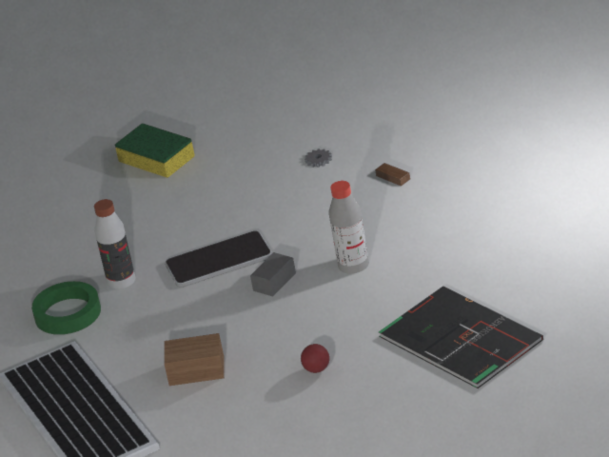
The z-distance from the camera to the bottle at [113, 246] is 12.8 feet.
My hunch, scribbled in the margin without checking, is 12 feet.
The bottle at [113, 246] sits 12.8 feet from the camera.
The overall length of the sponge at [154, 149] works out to 0.4 feet.
